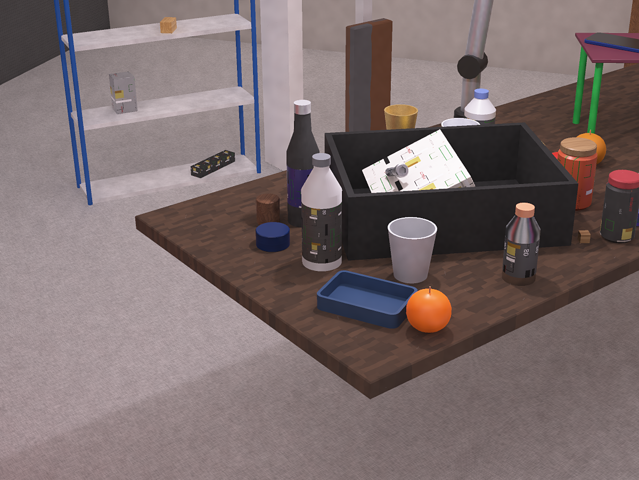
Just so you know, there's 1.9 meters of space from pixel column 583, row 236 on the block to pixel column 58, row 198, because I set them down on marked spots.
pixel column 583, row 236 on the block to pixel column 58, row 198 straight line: 1.9 meters
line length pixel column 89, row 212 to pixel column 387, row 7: 1.76 meters
